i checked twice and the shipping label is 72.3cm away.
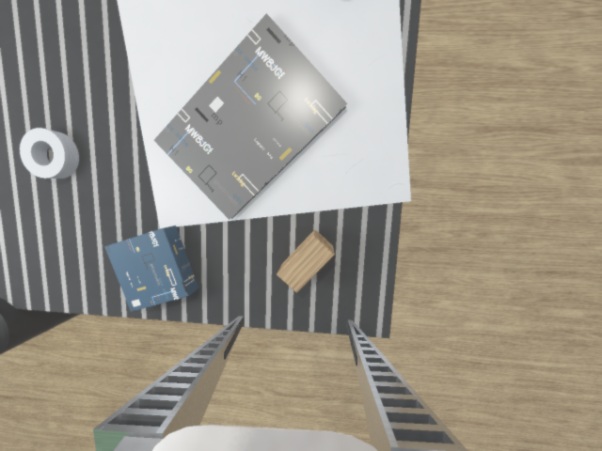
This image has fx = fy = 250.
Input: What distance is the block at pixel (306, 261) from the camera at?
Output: 27.9cm
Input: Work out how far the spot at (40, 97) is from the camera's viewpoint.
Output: 32.6cm
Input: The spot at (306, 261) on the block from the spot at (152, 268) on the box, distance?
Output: 20cm
